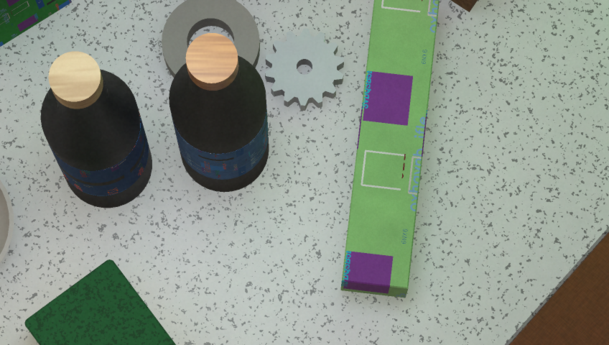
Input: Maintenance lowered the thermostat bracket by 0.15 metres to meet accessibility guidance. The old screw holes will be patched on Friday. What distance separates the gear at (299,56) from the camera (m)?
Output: Estimated at 1.52 metres.
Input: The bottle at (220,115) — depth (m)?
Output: Roughly 1.35 metres.
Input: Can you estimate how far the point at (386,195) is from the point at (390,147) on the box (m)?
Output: Around 0.03 metres.
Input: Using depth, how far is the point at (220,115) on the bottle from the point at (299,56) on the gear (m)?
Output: Approximately 0.18 metres.
